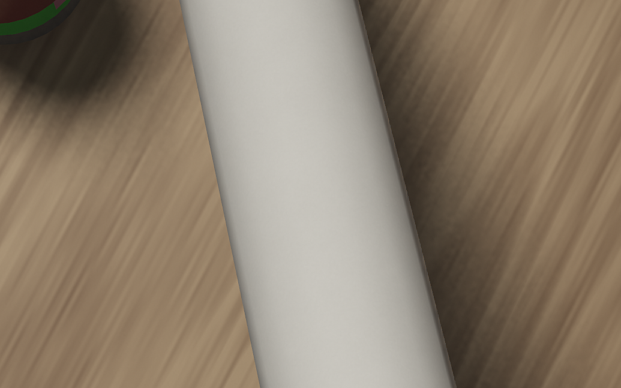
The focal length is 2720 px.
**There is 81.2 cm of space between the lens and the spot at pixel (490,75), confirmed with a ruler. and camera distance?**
81.2 cm.

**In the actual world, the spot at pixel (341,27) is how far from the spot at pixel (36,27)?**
18.2 cm.

